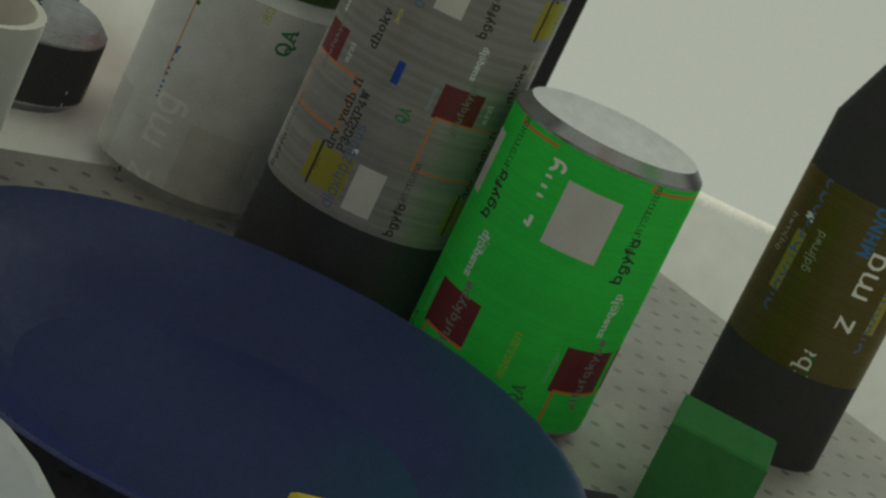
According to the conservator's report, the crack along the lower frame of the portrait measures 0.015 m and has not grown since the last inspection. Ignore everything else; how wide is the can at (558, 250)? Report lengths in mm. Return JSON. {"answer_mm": 72}
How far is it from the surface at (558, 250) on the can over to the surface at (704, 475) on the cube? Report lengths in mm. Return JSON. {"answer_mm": 93}
